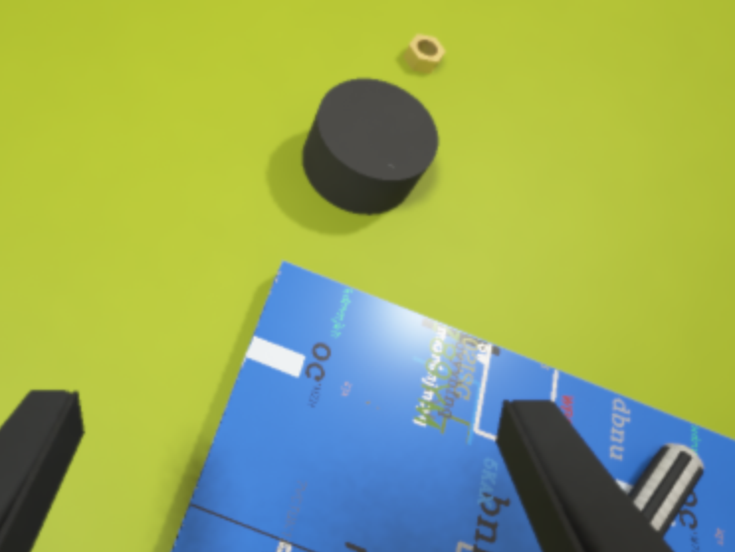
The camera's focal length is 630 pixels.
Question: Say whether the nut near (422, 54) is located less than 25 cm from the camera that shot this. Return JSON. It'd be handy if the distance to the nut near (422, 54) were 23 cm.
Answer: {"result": false}

